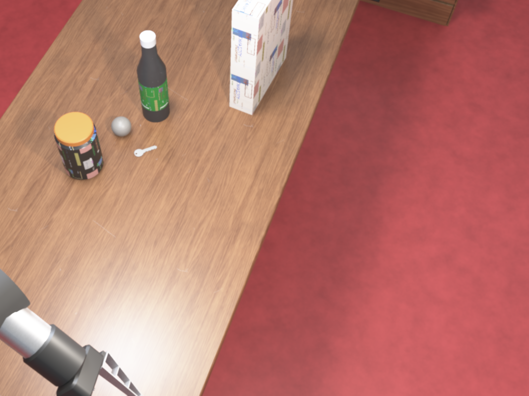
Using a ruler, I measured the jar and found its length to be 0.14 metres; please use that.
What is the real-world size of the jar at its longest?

0.14 metres

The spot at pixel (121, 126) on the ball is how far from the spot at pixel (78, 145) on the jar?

0.15 metres

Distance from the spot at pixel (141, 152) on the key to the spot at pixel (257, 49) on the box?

0.32 metres

